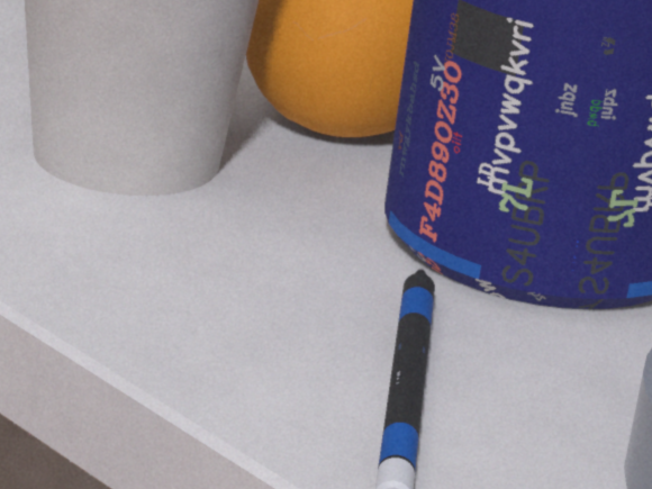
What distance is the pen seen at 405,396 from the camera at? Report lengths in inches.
20 inches

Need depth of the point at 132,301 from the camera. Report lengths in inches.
22 inches

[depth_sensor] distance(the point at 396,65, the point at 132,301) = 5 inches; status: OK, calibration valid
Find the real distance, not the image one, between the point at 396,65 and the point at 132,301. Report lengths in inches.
5 inches

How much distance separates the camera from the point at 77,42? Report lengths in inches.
23 inches

